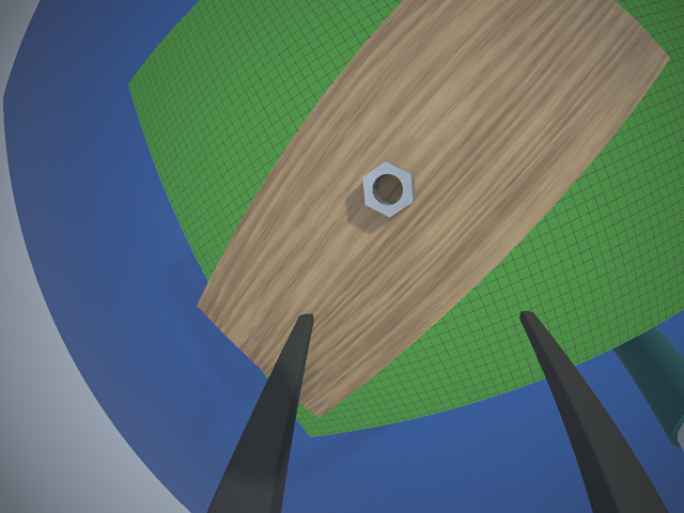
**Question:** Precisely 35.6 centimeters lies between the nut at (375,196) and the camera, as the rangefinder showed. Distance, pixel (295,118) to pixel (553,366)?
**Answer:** 38.5 centimeters.

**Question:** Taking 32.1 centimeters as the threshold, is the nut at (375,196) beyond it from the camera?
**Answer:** Yes.

